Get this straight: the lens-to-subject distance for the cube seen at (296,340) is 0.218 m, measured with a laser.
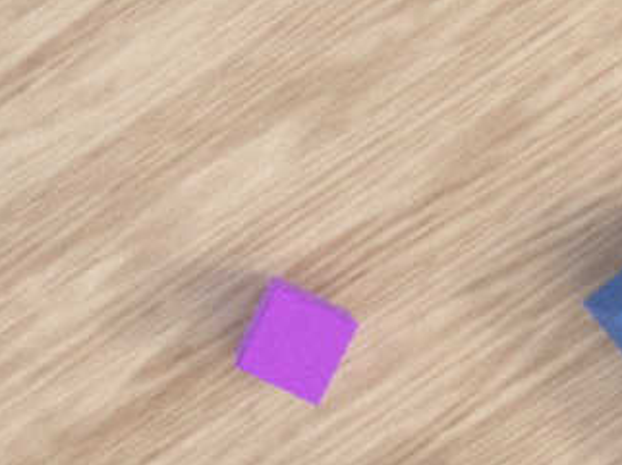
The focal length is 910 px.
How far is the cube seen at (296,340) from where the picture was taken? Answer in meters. 0.218
